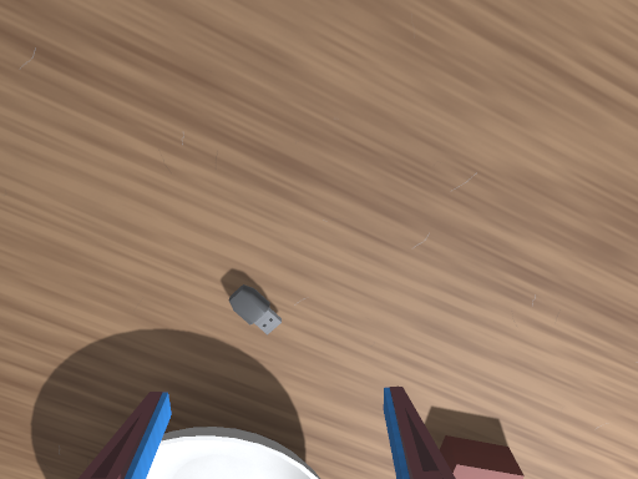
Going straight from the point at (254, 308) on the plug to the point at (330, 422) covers 10.1 centimetres.
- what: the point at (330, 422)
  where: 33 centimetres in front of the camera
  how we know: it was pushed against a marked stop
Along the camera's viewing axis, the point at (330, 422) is 33 centimetres out.
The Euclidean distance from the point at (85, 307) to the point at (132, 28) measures 15.7 centimetres.
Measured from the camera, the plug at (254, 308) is 28.7 centimetres away.
